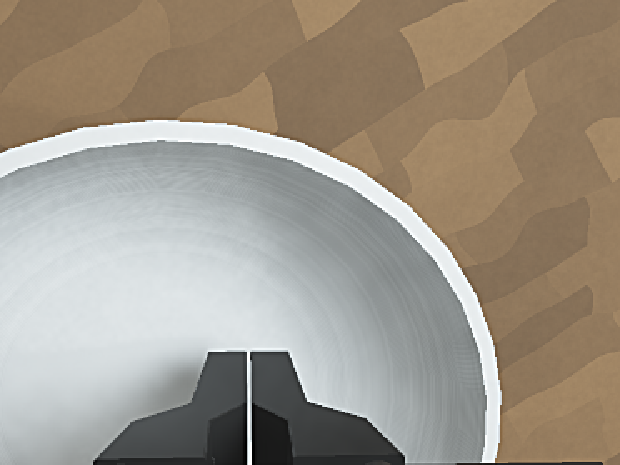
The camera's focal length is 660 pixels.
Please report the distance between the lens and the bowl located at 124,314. About 5.3 inches.
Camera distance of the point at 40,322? 5.1 inches, roughly.
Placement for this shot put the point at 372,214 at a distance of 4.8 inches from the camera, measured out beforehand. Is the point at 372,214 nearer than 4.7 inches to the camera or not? No.
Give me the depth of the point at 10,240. 4.7 inches from the camera.
